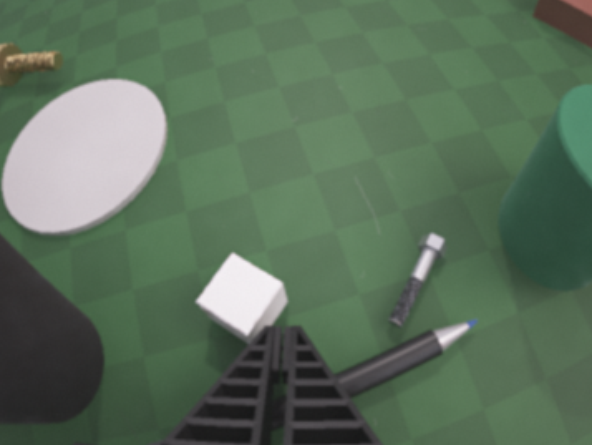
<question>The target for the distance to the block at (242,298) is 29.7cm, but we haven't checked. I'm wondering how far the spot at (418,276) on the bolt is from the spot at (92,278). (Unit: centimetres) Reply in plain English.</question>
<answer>~13.4cm</answer>
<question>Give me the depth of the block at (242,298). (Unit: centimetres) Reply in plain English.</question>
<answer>14.3cm.</answer>
